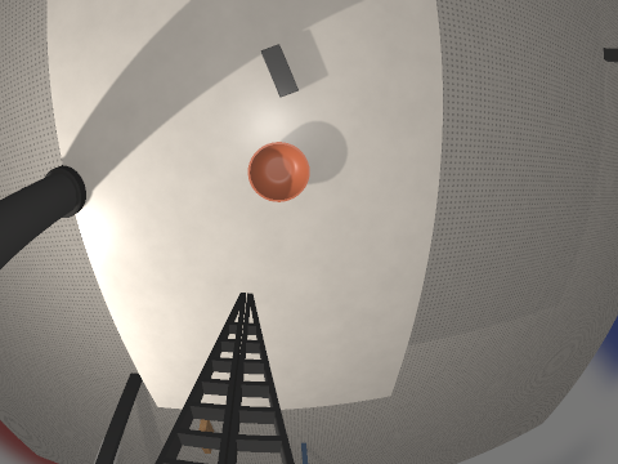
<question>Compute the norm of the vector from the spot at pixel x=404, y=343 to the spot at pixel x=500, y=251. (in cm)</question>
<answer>136.1</answer>
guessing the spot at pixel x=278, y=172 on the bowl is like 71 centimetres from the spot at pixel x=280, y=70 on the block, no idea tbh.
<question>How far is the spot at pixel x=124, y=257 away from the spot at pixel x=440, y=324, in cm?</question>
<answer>182.8</answer>
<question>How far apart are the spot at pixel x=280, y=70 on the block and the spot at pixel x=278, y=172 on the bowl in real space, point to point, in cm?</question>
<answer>14.5</answer>
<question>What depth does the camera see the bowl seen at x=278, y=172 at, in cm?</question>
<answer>42.5</answer>
